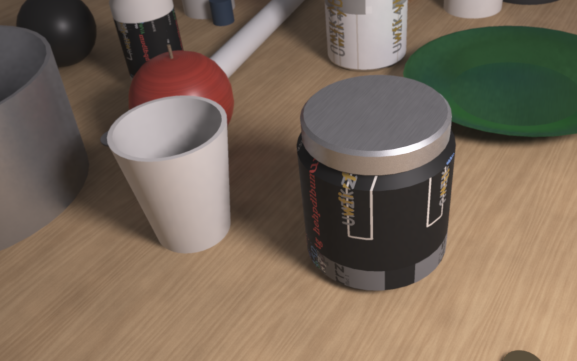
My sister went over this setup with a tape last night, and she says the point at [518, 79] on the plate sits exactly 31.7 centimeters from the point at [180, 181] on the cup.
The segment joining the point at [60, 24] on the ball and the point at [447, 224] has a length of 41.8 centimeters.
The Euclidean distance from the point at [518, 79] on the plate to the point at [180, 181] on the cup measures 31.7 centimeters.
